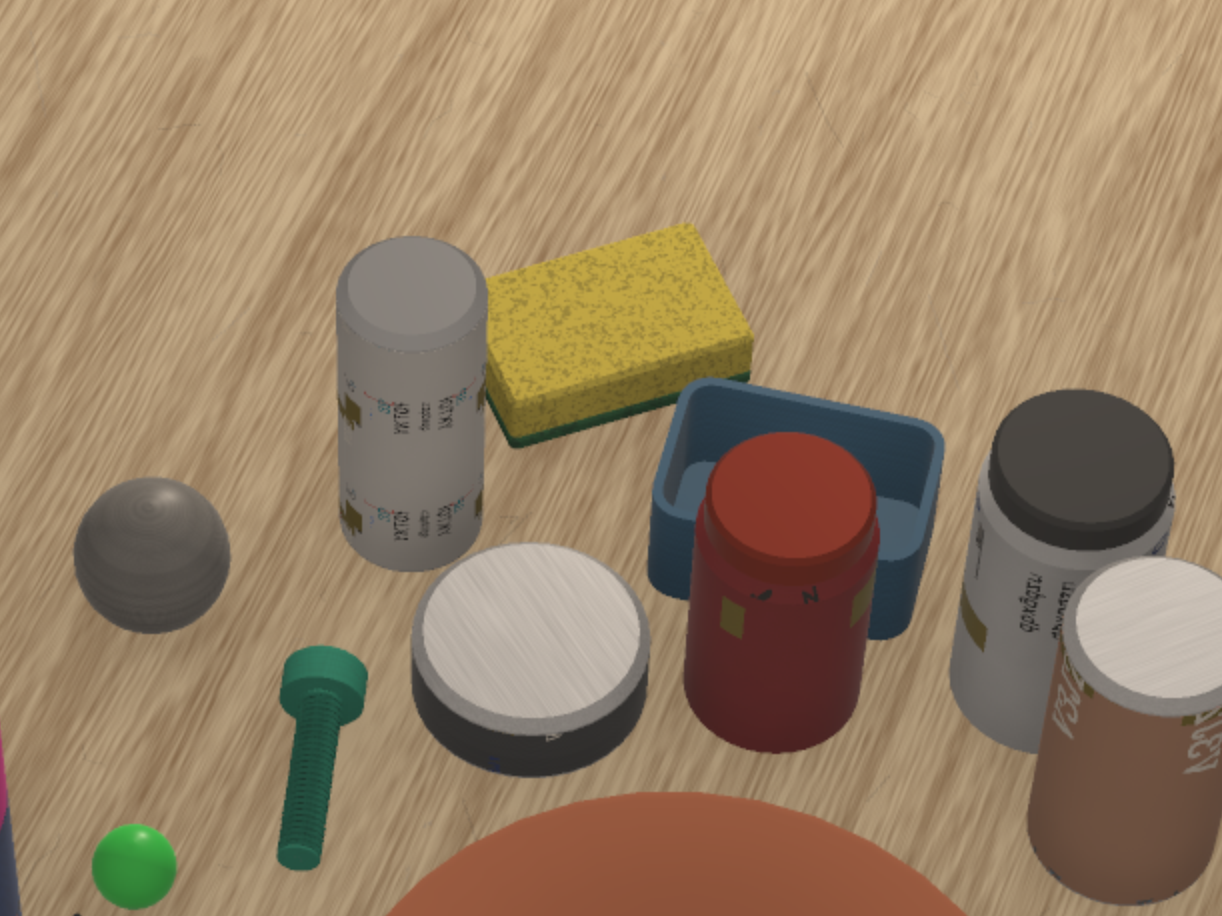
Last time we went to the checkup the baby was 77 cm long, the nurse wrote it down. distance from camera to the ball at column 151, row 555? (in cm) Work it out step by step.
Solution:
True size ≈ 5.5 cm
Opposite edges: (75, 555), (229, 555)
Apparent size = 229 - 75 = 154 px
Focal length ≈ 4680 px
Depth = focal length × true size / apparent size = 4680 × 5.5 / 154 = 167.1 cm
